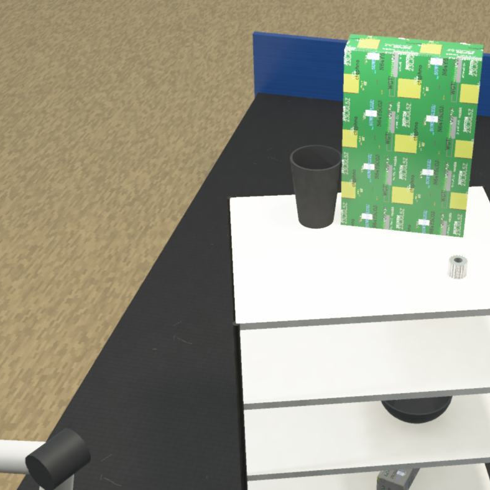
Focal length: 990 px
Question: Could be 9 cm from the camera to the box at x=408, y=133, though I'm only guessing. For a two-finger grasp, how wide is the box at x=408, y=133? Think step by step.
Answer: Distance from the camera: about 138.2 cm
Endpoints: (342, 127), (473, 141)
Size in the image = sqrt((473 - 342)^2 + (141 - 127)^2) = 132 px
Real size = distance from the camera * size in the image / focal length = 138.2 * 132 / 990 = 18.4 cm
